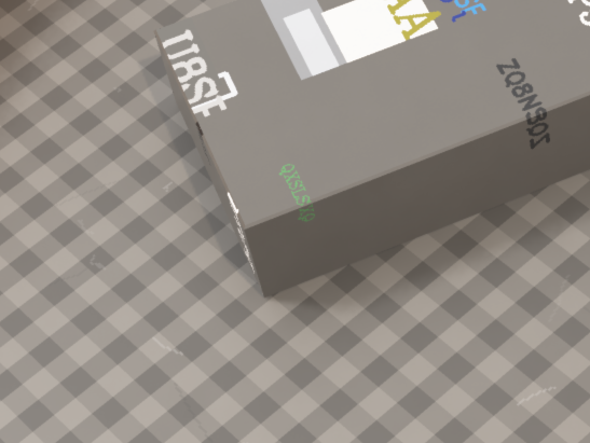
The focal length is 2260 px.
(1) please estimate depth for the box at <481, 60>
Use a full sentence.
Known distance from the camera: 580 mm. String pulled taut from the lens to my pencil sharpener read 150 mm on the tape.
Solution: The camera is separated from the box at <481, 60> by 580 mm.
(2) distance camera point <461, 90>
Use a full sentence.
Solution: Along the camera's viewing axis, point <461, 90> is 575 mm out.
